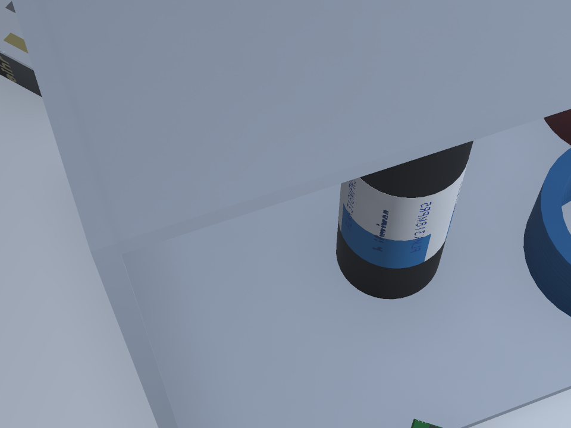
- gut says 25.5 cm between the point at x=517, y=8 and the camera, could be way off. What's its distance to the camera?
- about 28.3 cm
